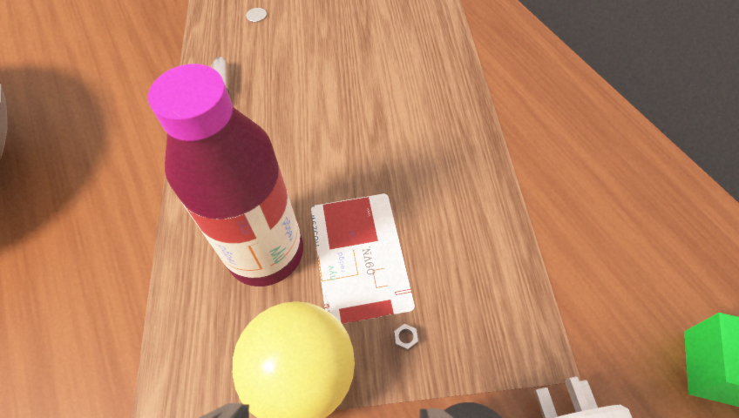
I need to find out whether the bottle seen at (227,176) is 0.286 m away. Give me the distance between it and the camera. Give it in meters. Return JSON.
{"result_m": 0.212}
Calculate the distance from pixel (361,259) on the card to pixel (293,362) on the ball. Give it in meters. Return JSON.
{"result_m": 0.103}
